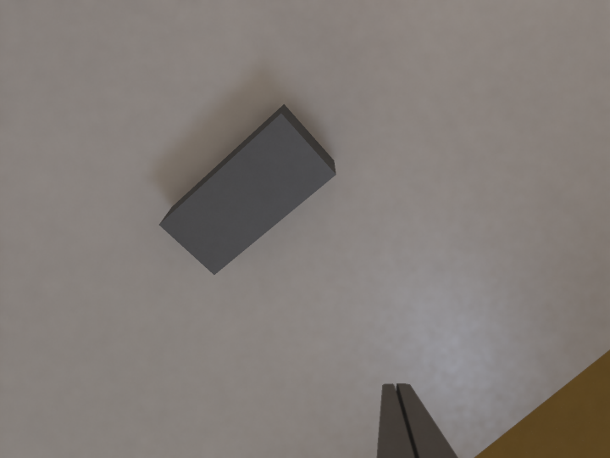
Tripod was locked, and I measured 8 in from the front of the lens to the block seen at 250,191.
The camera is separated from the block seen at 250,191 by 8 in.
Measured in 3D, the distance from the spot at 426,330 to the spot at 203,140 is 6 in.
